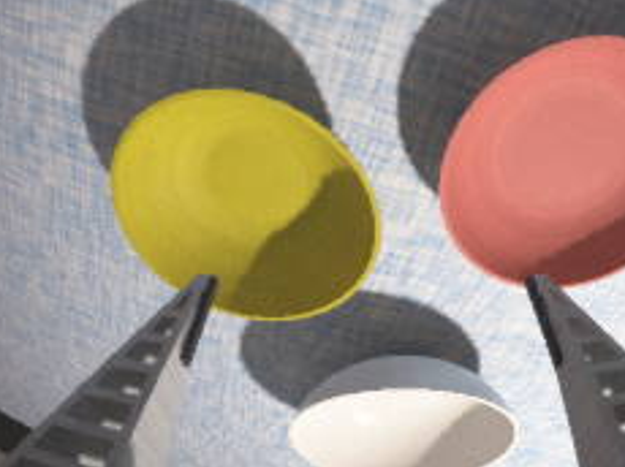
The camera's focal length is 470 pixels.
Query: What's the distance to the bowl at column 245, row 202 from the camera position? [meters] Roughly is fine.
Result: I'd estimate 0.27 m.
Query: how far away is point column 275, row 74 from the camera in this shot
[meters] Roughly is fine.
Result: 0.22 m from the camera.
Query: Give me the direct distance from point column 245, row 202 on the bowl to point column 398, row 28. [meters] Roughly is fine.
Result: About 0.13 m apart.
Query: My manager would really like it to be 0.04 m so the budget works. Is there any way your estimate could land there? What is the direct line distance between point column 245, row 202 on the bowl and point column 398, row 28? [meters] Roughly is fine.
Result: That's roughly 0.13 m.
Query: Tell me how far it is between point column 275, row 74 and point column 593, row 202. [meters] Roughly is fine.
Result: approx 0.19 m
